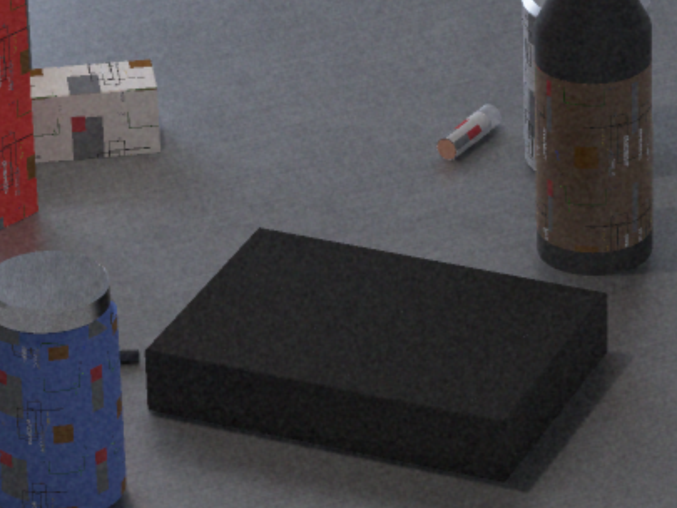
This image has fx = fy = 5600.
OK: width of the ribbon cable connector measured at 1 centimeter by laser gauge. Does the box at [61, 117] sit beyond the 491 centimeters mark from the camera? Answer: No
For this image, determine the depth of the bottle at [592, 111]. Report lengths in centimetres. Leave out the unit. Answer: 312
